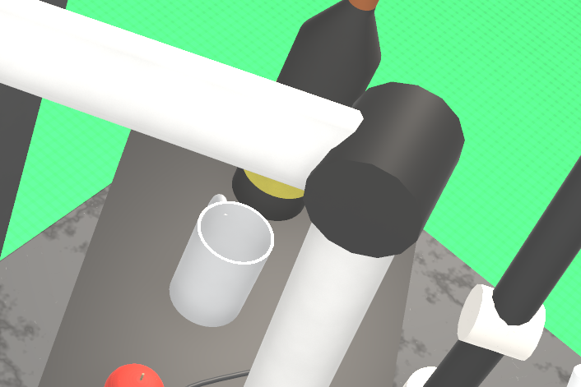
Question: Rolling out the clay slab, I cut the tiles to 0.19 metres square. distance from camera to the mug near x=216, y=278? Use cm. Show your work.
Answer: True span ~ 13.5 cm
Edge pixels: (191, 321), (249, 206)
Span in the image = sqrt((249 - 191)**2 + (321 - 206)**2) = 129 px
Focal length ~ 1400 px
Distance = focal length * true span / span in the image = 1400 * 13.5 / 129 = 146.5 cm
